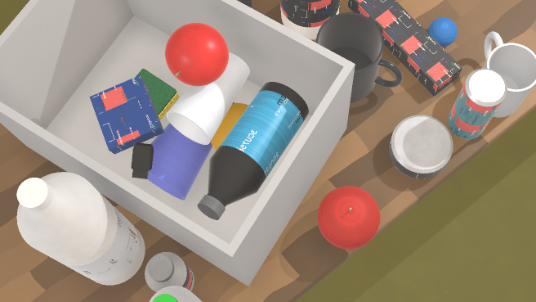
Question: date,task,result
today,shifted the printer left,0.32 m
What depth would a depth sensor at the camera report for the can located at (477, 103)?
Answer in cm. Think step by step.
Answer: Real size ≈ 5.0 cm
Edge pixels: (458, 95), (494, 112)
Size in the image = √((494 - 458)² + (112 - 95)²) = 40 px
Focal length ≈ 740 px
Depth = focal length · real size / size in the image = 740 · 5.0 / 40 = 92.5 cm
